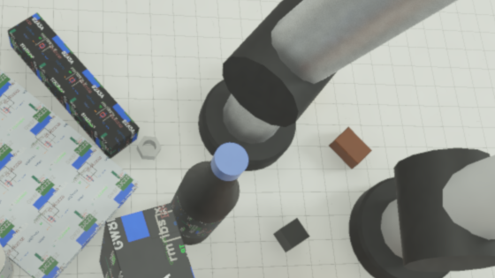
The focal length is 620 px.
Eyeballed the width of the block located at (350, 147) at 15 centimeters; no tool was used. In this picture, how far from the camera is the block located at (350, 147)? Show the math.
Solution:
Physical size ≈ 4.2 cm
Edges: (339, 136), (361, 160)
Size in the image = √((361 − 339)² + (160 − 136)²) = 33 px
Distance from the camera = focal length × physical size ÷ size in the image = 620 × 4.2 ÷ 33 = 78.9 cm
